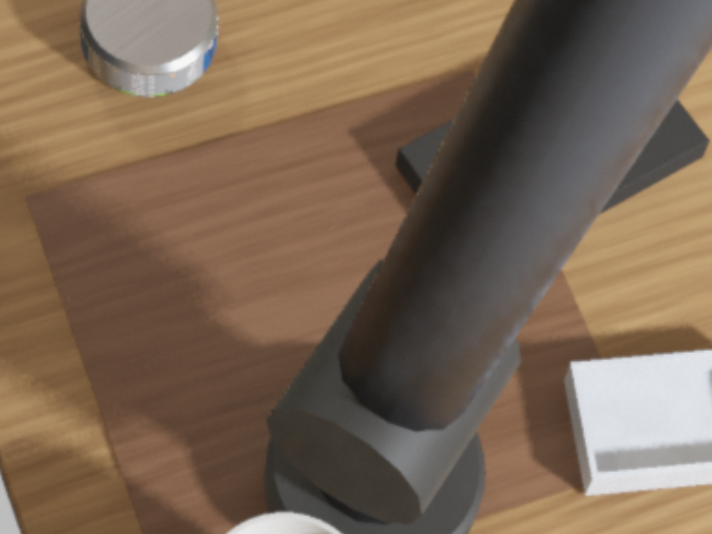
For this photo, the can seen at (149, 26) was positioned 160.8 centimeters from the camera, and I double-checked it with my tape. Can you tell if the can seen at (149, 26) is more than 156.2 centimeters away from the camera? yes
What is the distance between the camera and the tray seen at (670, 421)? ~155 centimeters
